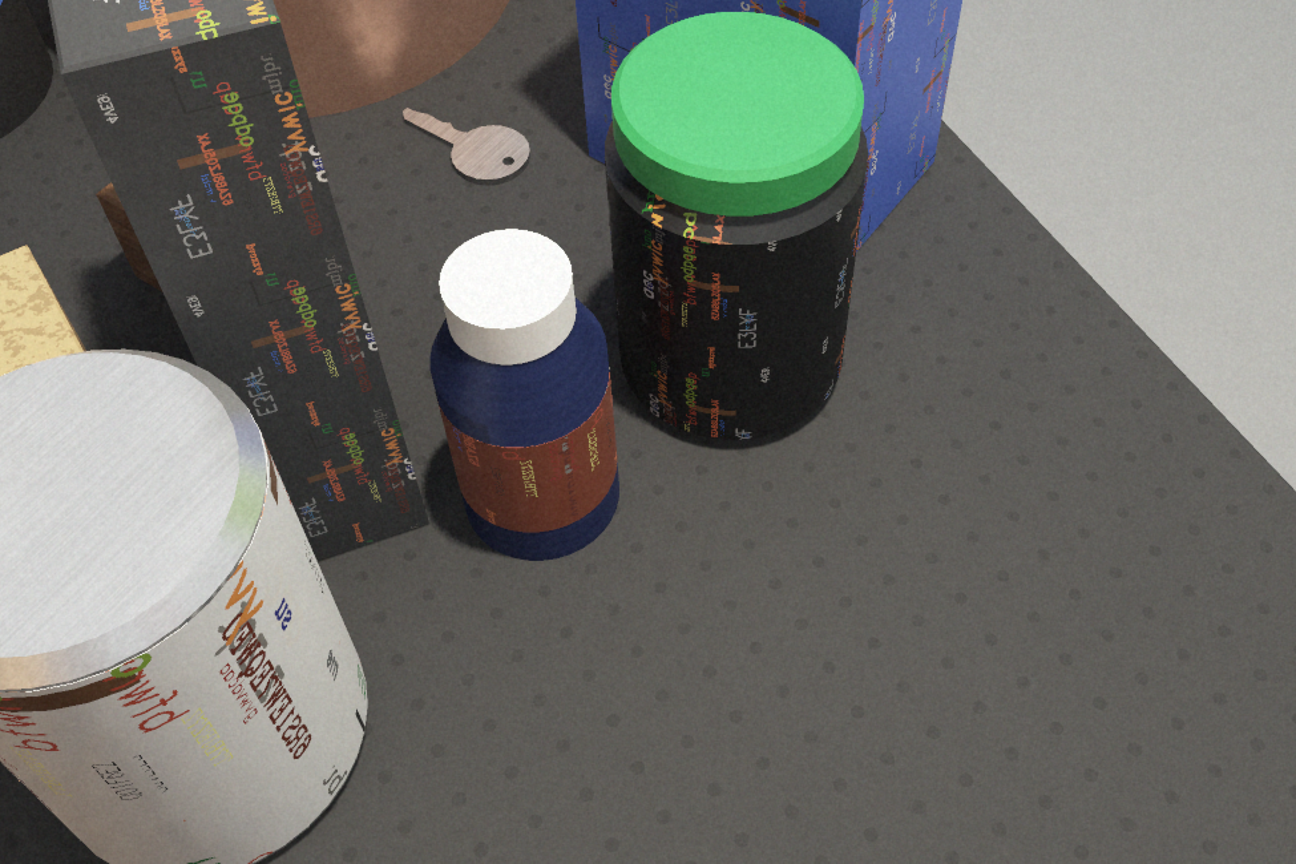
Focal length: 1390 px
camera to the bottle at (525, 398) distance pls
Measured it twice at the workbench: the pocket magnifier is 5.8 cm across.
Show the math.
Physical size ~ 4.1 cm
Endpoints: (439, 404), (610, 385)
Size in the image = sqrt((610 - 439)**2 + (404 - 385)**2) = 172 px
Distance from the camera = focal length * physical size / size in the image = 1390 * 4.1 / 172 = 33.1 cm
